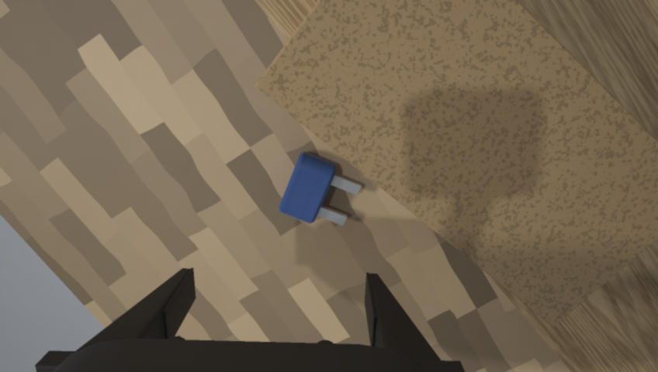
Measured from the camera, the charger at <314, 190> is 23.8 cm away.
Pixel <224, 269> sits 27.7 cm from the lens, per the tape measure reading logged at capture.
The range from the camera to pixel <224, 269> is 27.7 cm.
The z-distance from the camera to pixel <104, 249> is 27.3 cm.
